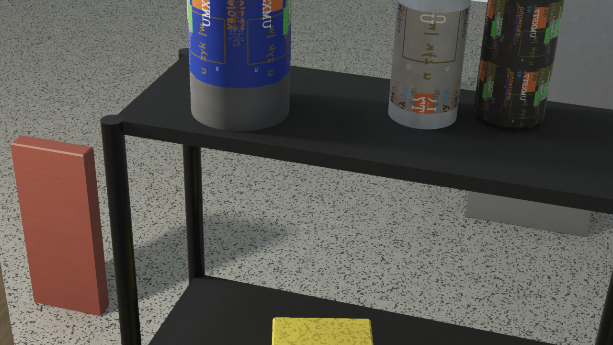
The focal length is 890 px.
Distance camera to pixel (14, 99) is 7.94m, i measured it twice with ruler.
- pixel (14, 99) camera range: 7.94m
